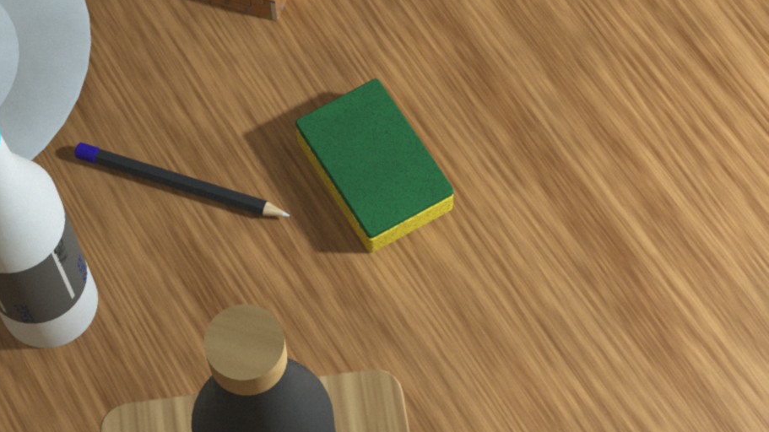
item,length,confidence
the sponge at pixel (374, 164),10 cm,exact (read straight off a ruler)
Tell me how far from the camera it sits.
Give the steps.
Real size ≈ 10.0 cm (as stated)
Endpoints: (333, 100), (416, 228)
Size in pixels = √((416 − 333)² + (228 − 100)²) = 153 px
Focal length ≈ 1730 px
Distance = focal length × real size / size in pixels = 1730 × 10.0 / 153 = 113.1 cm
